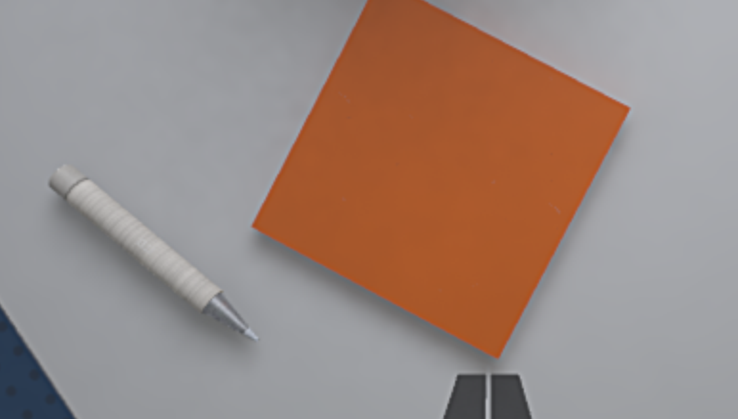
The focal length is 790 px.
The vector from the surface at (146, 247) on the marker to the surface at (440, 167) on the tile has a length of 11.2 cm.
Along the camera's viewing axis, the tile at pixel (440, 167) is 28.7 cm out.
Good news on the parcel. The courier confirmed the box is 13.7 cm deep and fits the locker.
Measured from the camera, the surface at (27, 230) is 32.8 cm away.
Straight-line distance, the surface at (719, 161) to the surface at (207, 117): 19.3 cm.
